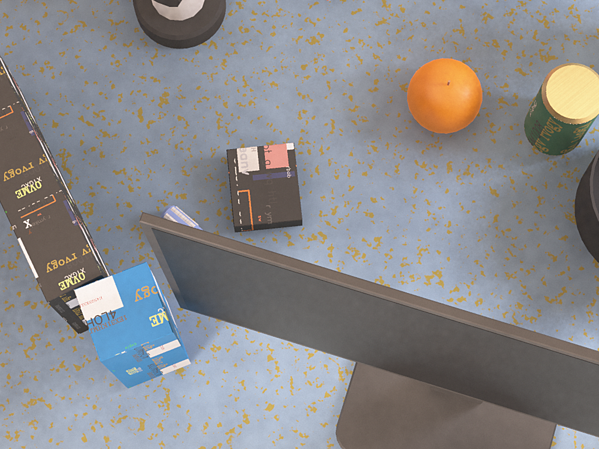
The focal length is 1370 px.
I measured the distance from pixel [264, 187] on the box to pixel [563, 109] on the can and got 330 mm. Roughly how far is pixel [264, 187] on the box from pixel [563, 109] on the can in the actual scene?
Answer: 330 mm
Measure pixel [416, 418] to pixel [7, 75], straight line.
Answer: 553 mm
